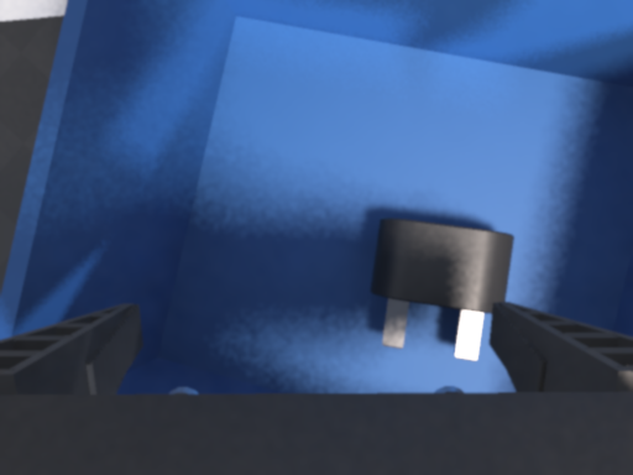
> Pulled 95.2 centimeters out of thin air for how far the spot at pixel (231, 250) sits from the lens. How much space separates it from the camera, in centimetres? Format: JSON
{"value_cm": 17.9}
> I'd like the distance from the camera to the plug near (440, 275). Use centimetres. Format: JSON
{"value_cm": 14.8}
